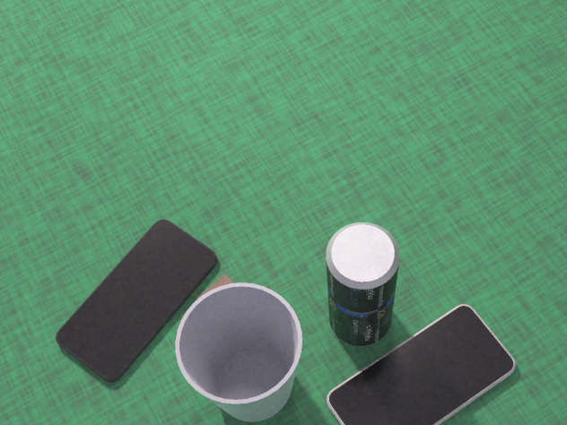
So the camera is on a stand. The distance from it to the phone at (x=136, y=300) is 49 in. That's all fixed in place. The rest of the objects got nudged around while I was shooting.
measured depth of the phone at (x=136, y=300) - 49 in.
